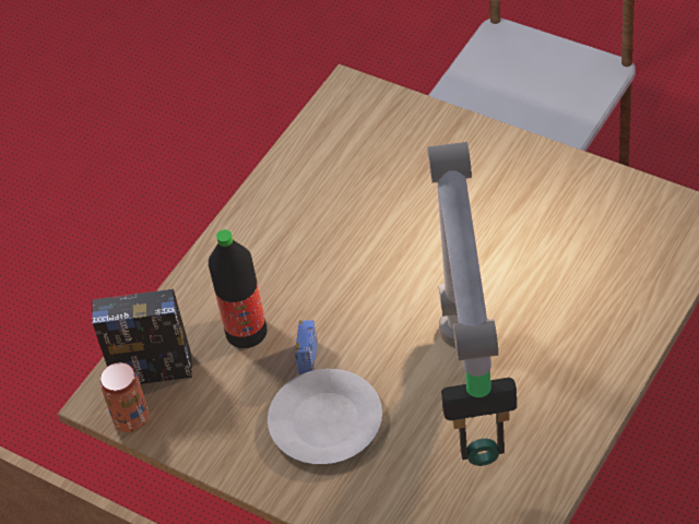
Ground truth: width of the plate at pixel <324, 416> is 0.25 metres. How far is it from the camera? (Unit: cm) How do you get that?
Actual size ≈ 25.0 cm (from the question)
Edge pixels: (268, 416), (381, 416)
Size in pixels = 381 - 268 = 113 px
Focal length ≈ 1820 px
Distance = focal length · actual size / size in pixels = 1820 · 25.0 / 113 = 402.7 cm
